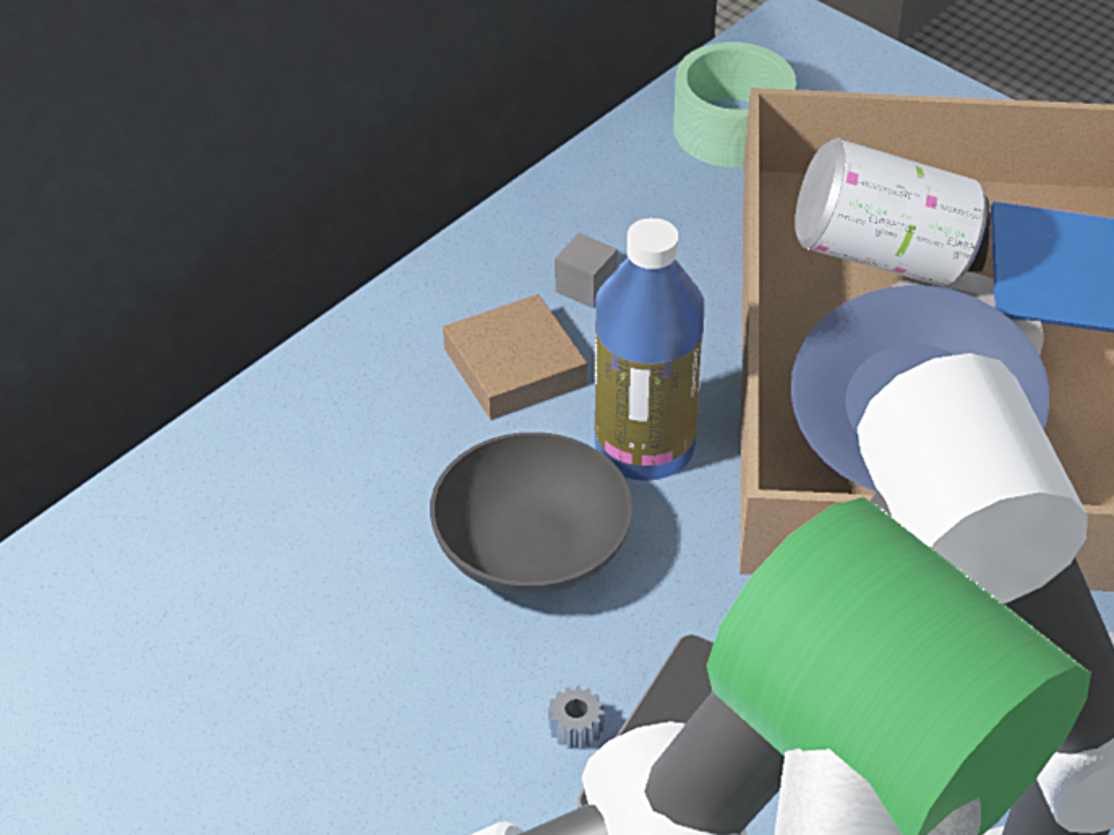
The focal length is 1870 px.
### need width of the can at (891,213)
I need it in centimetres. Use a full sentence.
In reality, the can at (891,213) is 7.3 centimetres wide.

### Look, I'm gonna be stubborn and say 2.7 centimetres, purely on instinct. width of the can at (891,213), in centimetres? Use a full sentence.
The width across the can at (891,213) works out to 7.3 centimetres.

